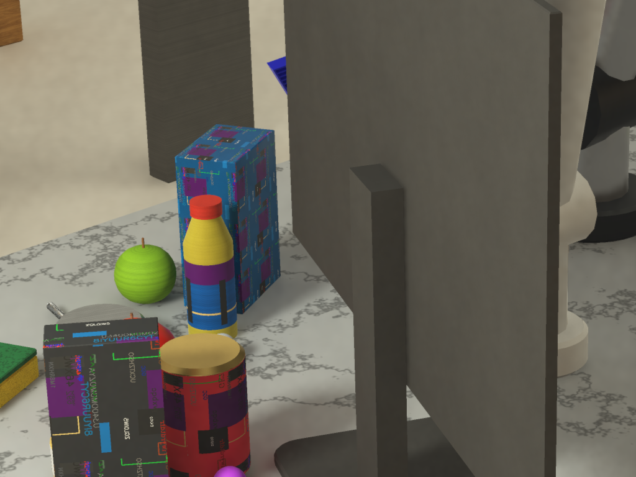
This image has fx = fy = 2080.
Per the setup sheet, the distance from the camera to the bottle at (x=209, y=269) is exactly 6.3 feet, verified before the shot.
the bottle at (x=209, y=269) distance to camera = 6.3 feet.
